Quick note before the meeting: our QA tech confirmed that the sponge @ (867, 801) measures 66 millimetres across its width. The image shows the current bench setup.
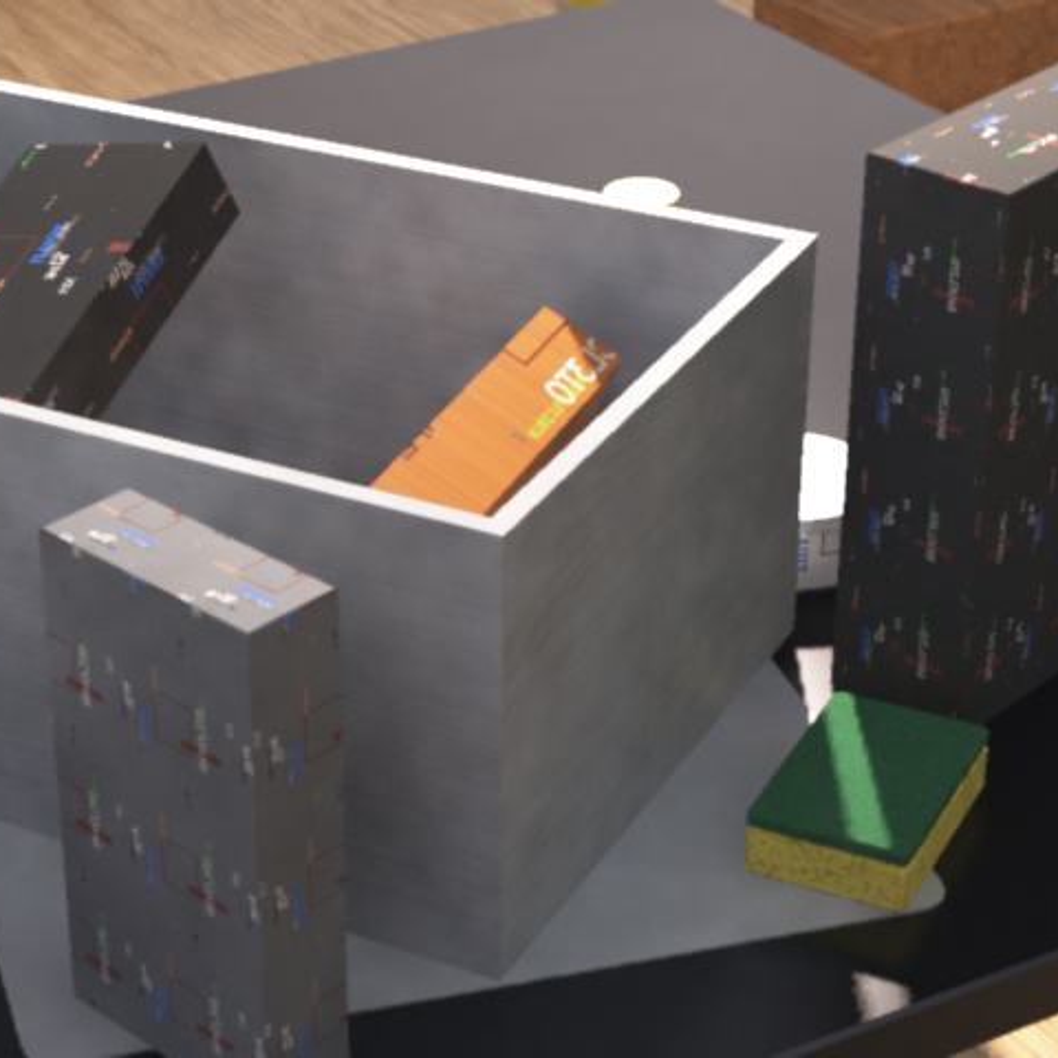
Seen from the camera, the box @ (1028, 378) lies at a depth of 1093 millimetres.
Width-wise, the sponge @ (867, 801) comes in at 66 millimetres.
